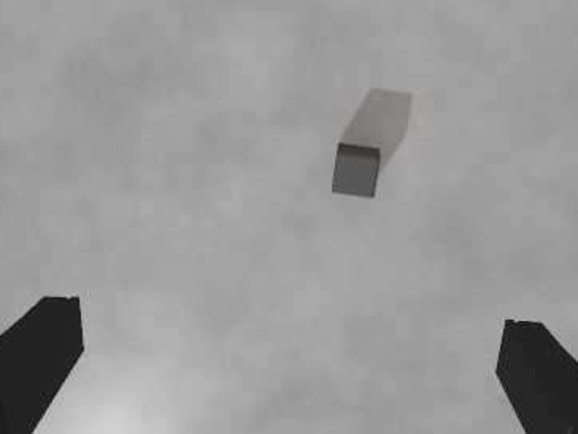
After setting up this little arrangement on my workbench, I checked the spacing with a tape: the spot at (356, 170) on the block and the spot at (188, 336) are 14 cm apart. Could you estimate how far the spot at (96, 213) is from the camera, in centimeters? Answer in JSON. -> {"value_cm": 28.6}
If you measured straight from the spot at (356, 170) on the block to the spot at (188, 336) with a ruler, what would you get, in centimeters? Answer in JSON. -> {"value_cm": 14}
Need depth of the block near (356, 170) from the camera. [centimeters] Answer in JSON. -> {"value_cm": 24.1}
